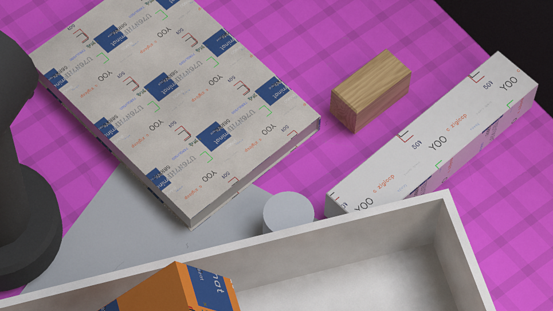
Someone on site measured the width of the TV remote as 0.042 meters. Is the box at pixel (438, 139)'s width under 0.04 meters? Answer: no
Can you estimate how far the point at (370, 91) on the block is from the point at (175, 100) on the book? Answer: Somewhere around 0.16 meters.
